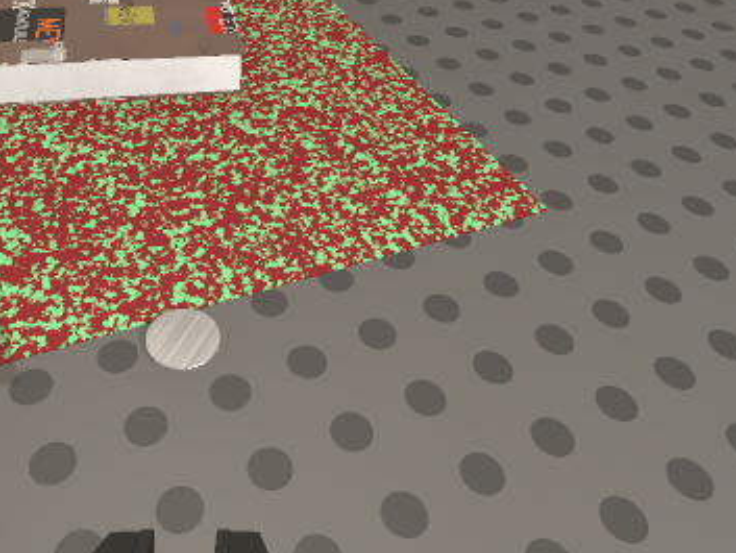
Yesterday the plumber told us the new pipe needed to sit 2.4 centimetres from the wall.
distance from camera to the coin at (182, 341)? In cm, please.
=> 20.8
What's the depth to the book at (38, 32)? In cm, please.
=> 28.4
